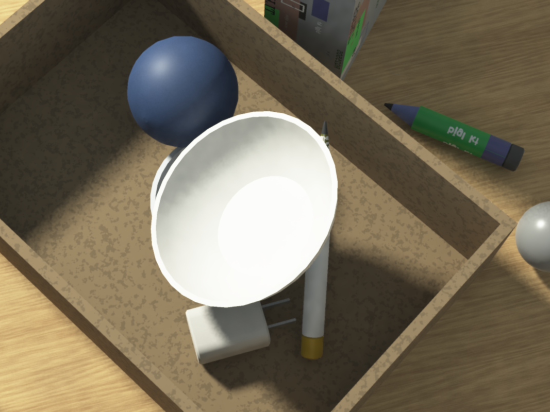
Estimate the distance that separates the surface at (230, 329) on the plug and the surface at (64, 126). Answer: 177 millimetres
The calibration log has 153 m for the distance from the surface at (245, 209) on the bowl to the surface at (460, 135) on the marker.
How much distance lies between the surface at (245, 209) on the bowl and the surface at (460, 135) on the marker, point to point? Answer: It looks closer to 153 millimetres, so I'd double-check that 153 m.
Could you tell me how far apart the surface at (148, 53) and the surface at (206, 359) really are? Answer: 182 millimetres
